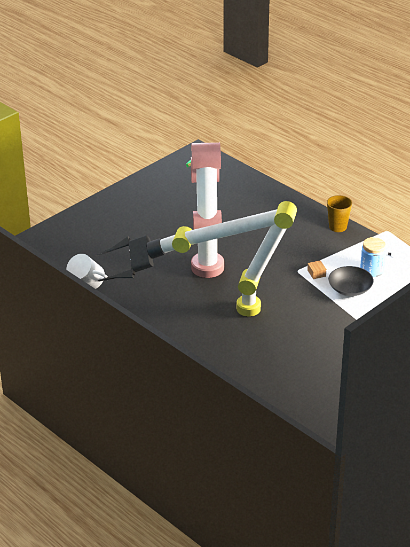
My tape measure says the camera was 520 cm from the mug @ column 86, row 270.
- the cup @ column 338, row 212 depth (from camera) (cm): 553
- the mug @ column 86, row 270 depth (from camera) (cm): 520
